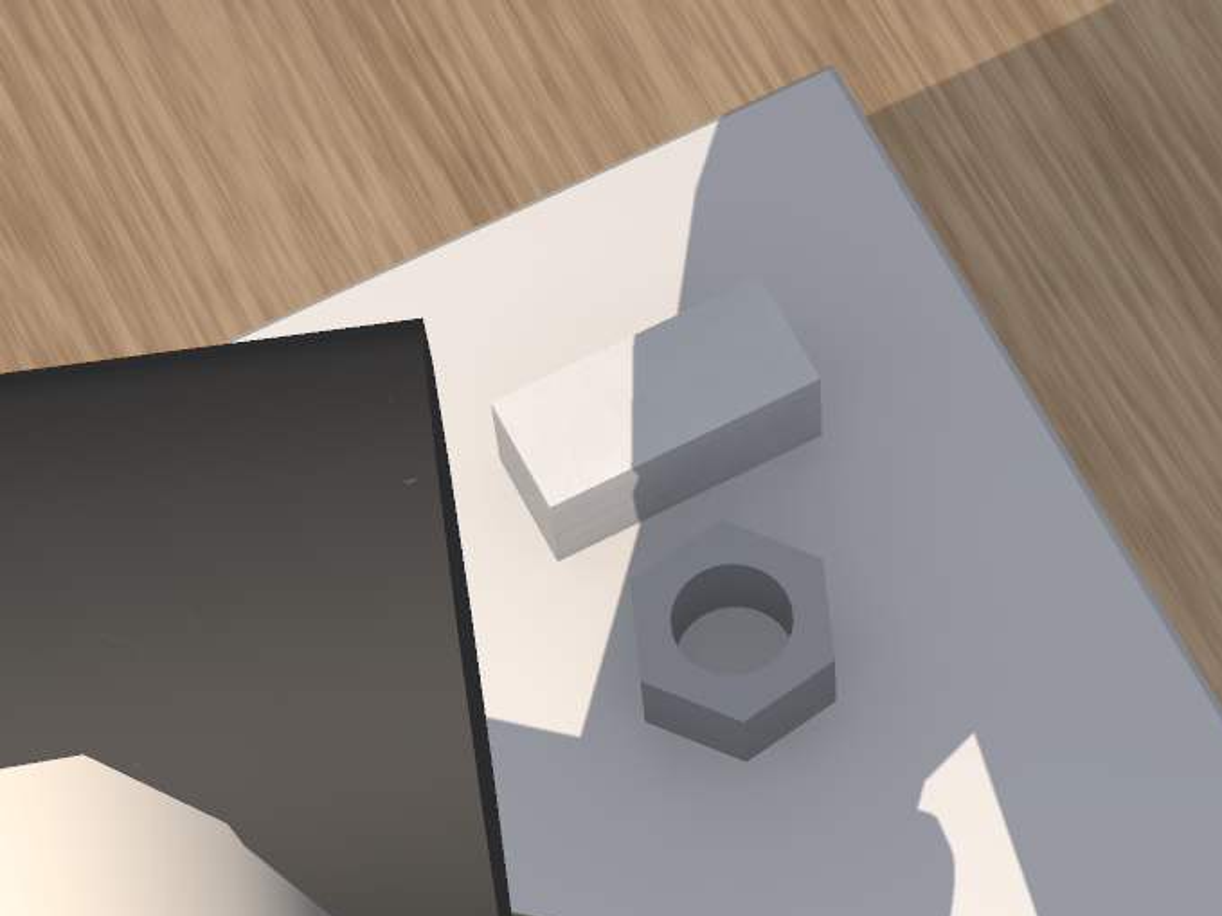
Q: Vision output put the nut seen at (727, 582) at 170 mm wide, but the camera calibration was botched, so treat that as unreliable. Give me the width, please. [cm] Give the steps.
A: Distance from the camera ≈ 101.9 cm
Endpoints: (638, 649), (830, 629)
Apparent span = sqrt((830 - 638)^2 + (649 - 629)^2) = 193 px
Focal length ≈ 5170 px
Real span = distance from the camera * apparent span / focal length = 101.9 * 193 / 5170 = 3.8 cm
